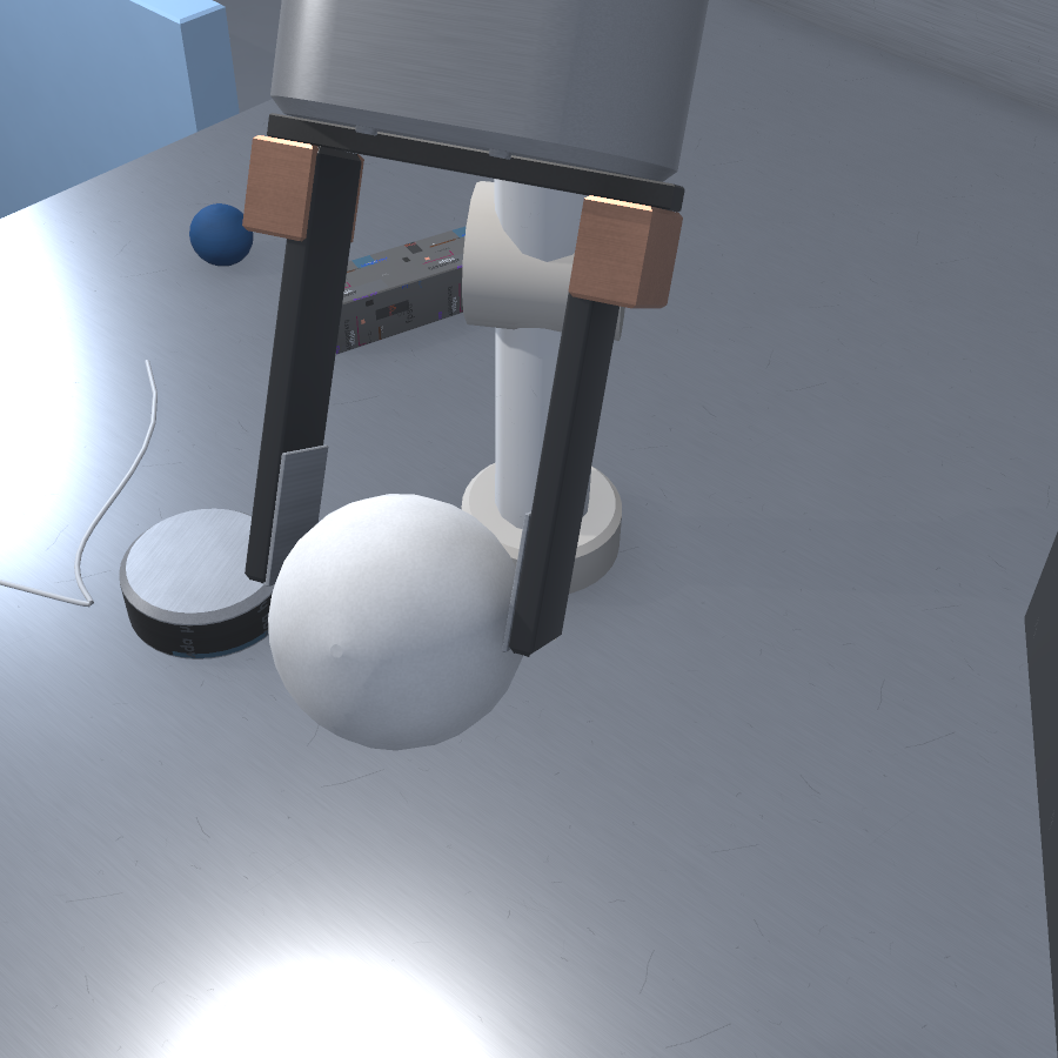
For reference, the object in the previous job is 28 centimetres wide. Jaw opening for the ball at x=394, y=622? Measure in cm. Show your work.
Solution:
Distance from the camera ≈ 34.9 cm
Endpoints: (270, 632), (506, 613)
Size in pixels = √((506 - 270)² + (632 - 613)²) = 237 px
Focal length ≈ 1410 px
Physical size = distance from the camera · size in pixels / focal length = 34.9 · 237 / 1410 = 5.9 cm
